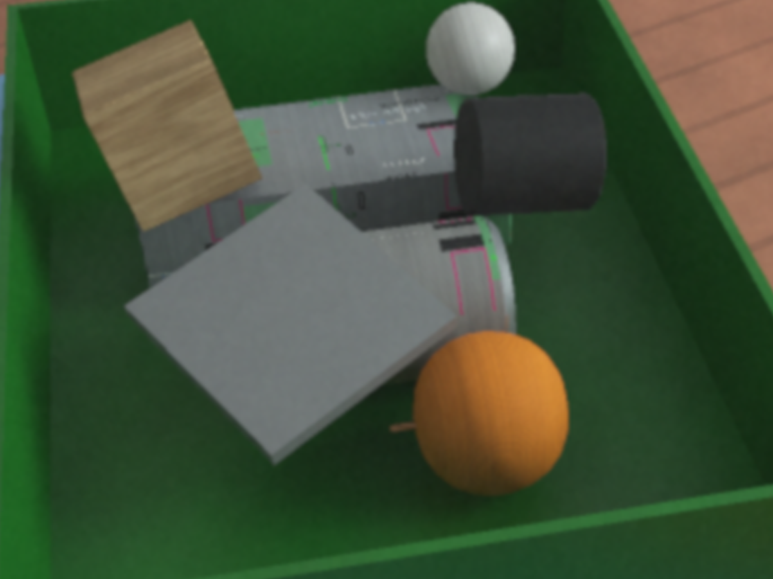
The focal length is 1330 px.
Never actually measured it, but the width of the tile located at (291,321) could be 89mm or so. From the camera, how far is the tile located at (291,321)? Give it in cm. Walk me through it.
Actual size ≈ 9.3 cm
Edge pixels: (198, 386), (380, 249)
Apparent size = √((380 - 198)² + (386 - 249)²) = 228 px
Distance from the camera = focal length × actual size / apparent size = 1330 × 9.3 / 228 = 54.3 cm
